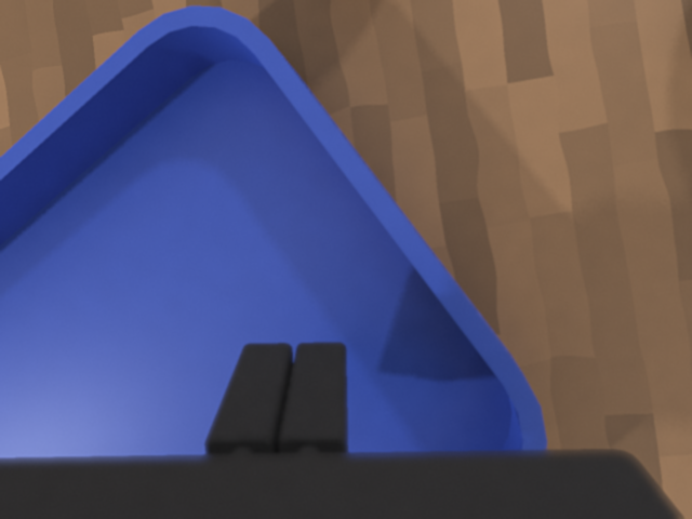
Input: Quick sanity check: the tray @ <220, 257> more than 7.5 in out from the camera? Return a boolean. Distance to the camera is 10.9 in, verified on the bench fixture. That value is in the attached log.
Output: true
